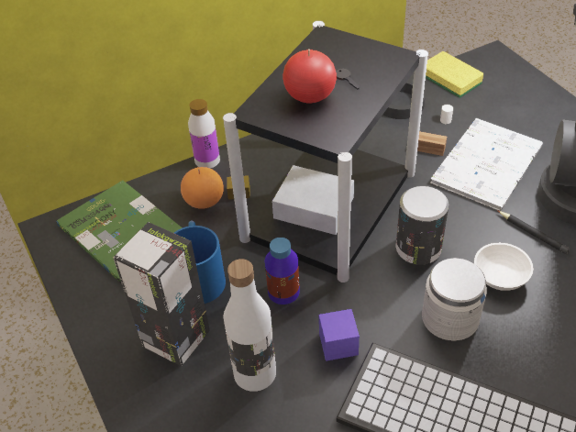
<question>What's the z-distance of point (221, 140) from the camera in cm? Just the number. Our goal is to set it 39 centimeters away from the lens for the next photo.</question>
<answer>187</answer>
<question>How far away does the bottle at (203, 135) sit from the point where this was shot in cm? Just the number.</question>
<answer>129.3</answer>
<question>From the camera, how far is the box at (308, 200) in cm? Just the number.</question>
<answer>120.1</answer>
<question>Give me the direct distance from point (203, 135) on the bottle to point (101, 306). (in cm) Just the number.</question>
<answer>34.2</answer>
